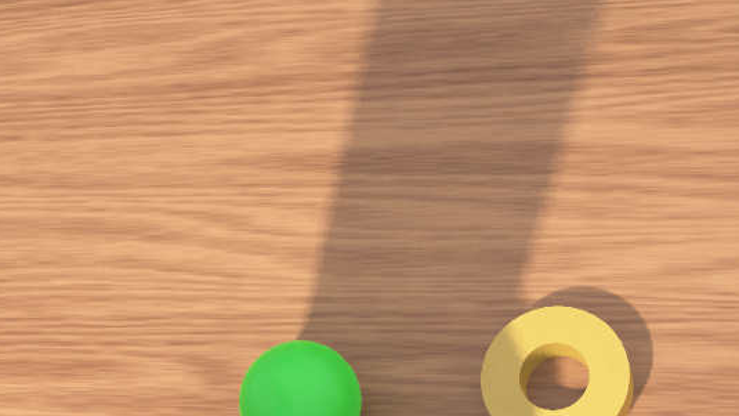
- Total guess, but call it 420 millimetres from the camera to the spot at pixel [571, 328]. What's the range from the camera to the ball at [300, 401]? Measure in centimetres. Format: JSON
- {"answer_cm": 53.3}
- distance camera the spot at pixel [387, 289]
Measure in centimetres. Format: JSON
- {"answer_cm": 60.5}
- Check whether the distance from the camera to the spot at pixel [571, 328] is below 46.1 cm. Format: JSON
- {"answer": false}
